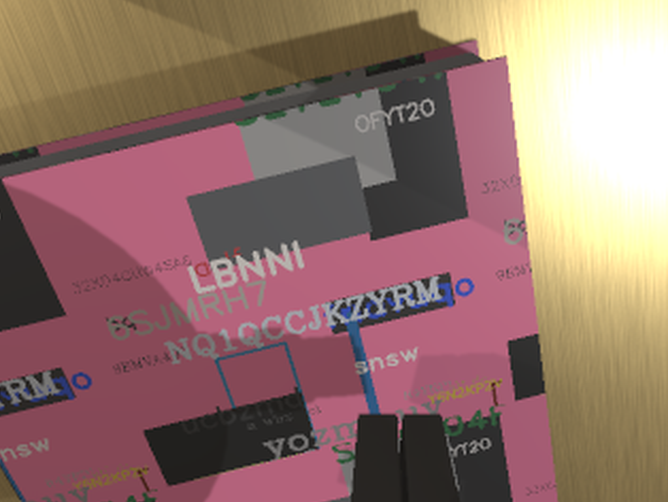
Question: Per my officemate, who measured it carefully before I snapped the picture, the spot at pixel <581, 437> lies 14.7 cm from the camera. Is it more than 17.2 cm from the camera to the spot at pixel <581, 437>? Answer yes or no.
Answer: No.

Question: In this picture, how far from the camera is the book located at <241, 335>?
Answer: 11.1 cm.

